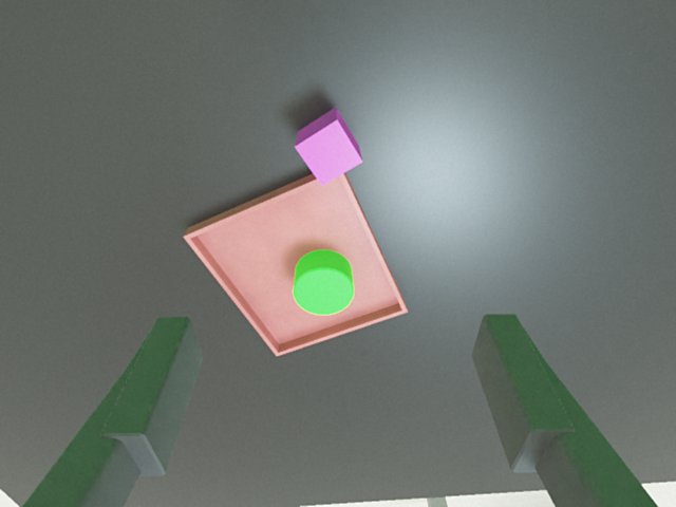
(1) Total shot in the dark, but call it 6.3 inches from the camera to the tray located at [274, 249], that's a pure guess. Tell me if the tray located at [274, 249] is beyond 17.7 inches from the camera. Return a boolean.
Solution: False
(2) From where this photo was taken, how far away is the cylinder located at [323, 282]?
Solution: 12.7 inches
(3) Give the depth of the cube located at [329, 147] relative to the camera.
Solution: 10.2 inches
